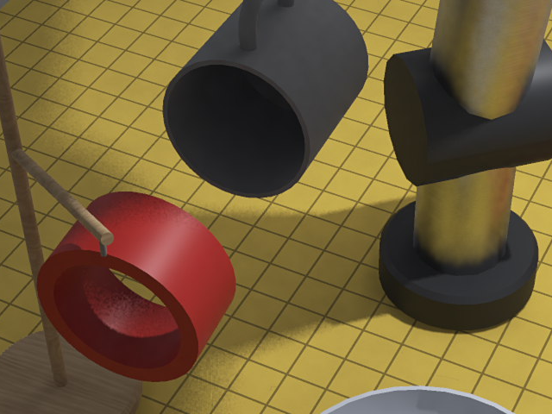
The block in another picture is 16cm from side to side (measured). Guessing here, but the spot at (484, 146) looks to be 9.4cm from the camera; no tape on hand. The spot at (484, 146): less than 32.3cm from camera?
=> No
